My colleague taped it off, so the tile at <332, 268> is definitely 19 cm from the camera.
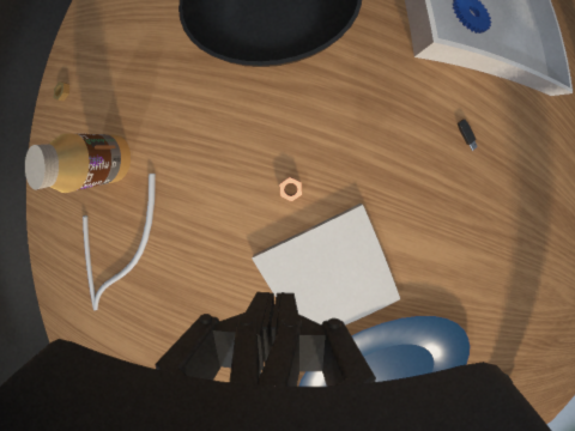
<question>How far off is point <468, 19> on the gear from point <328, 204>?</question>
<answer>roughly 21 cm</answer>
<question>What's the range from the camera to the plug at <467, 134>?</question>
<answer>roughly 16 cm</answer>
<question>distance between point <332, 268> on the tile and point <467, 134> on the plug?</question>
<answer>roughly 16 cm</answer>
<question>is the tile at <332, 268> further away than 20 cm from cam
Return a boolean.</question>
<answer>false</answer>
